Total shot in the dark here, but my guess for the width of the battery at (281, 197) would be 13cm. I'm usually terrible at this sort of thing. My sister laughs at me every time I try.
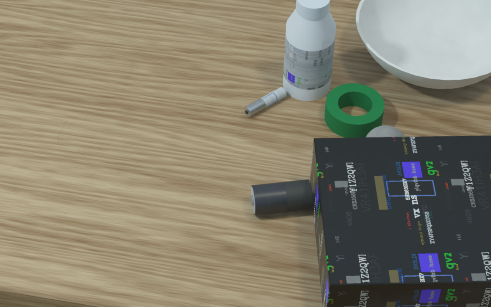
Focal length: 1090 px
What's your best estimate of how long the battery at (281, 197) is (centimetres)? 5.2cm
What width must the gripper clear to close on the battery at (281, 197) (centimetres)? 2.5cm
